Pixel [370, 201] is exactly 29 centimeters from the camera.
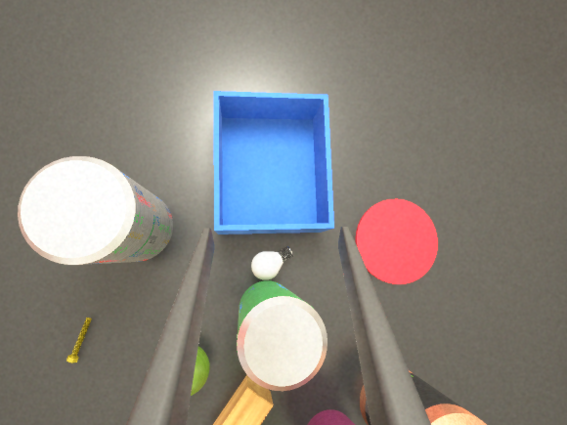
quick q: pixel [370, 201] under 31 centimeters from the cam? Yes
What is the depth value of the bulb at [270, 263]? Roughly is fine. 25 centimeters
